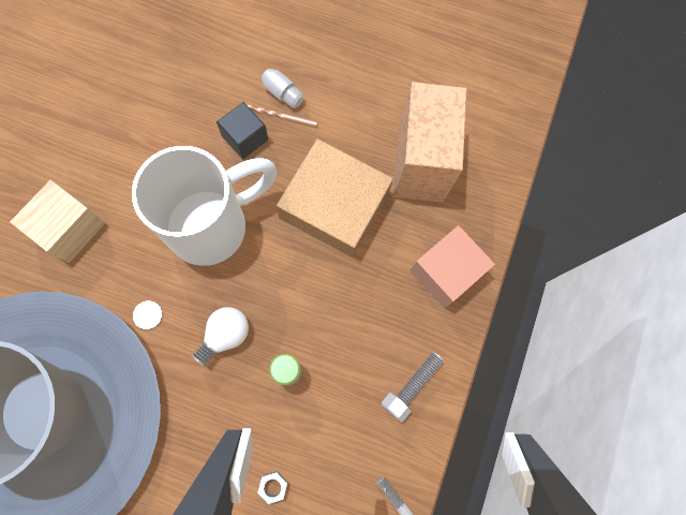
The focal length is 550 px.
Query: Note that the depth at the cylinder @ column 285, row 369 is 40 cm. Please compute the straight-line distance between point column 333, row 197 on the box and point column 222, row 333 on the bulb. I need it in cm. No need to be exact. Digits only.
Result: 14
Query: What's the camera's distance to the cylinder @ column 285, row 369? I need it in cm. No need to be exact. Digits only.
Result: 40
